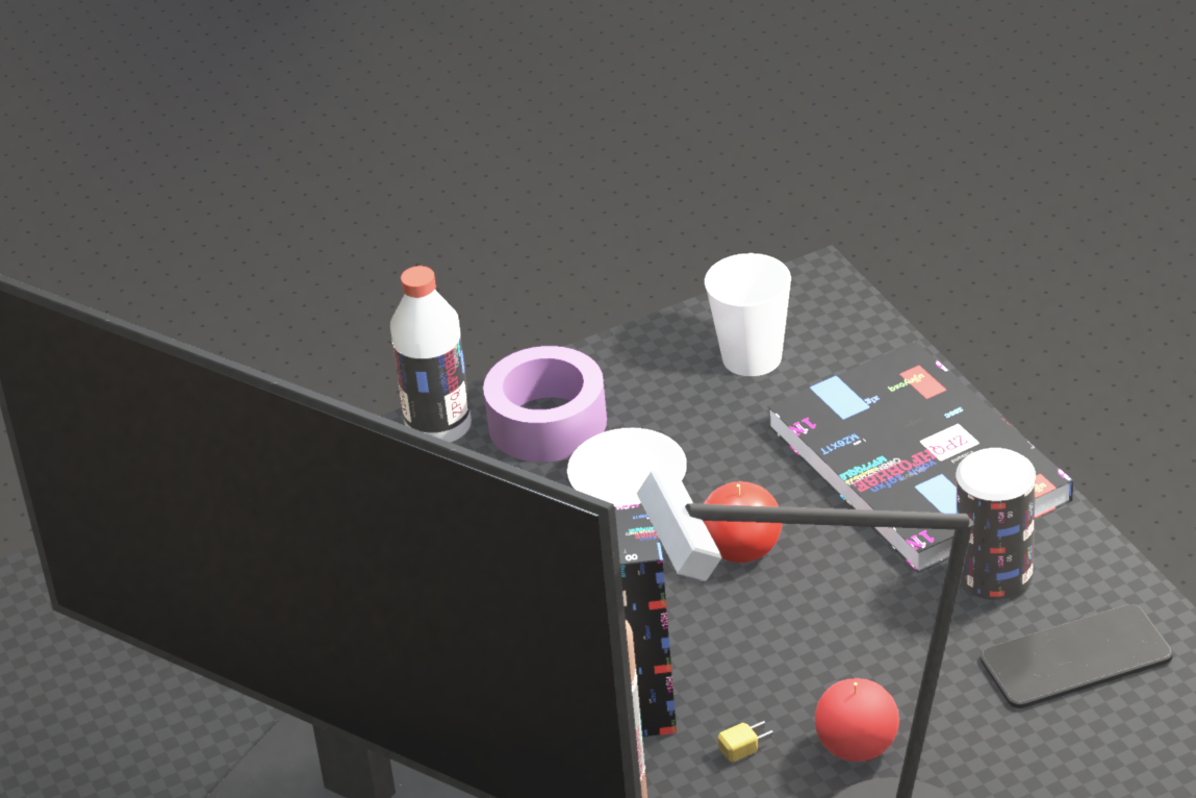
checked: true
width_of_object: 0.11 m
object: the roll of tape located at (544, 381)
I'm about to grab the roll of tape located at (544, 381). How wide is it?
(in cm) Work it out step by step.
Actual size = 11.0 cm (from the question)
Answer: 11.0 cm
